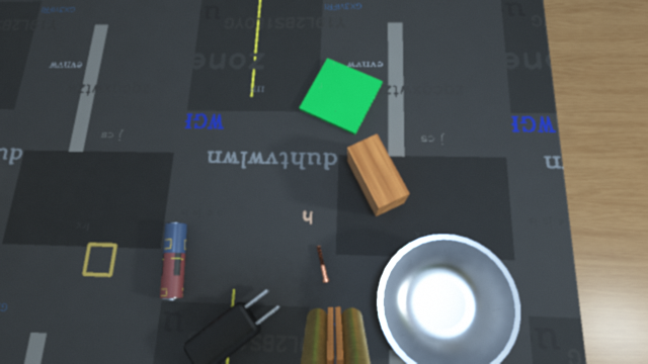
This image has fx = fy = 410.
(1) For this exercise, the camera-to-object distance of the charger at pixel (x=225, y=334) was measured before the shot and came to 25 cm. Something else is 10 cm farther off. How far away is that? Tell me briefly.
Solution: That would be 35 cm.
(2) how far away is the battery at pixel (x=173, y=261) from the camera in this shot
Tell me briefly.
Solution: It's 26.7 cm away.
